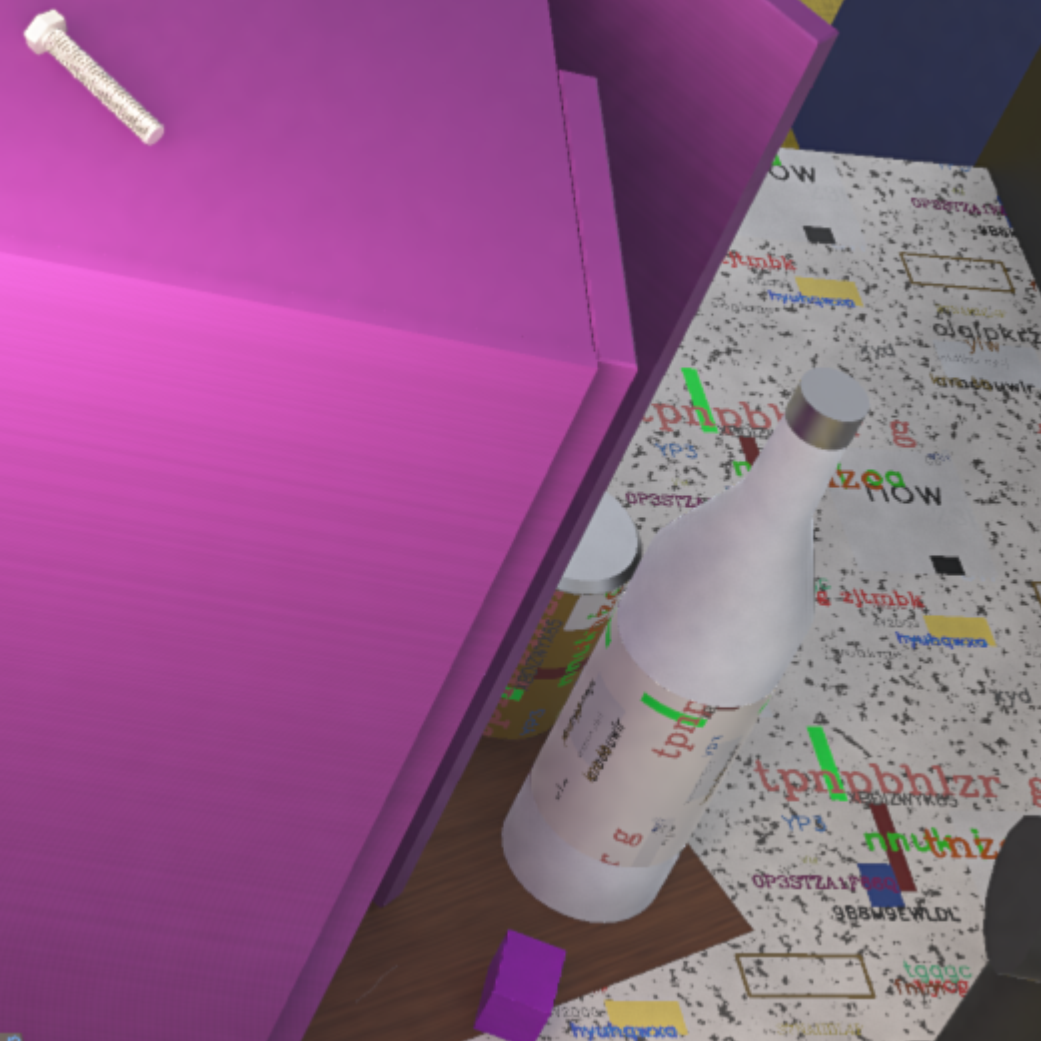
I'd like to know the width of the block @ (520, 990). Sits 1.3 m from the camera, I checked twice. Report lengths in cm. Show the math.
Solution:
Distance: about 130.0 cm (your figure)
Opposite edges: (487, 977), (553, 1002)
Size in the image = sqrt((553 - 487)^2 + (1002 - 977)^2) = 71 px
Focal length: about 4230 px
Physical size = distance * size in the image / focal length = 130.0 * 71 / 4230 = 2.2 cm
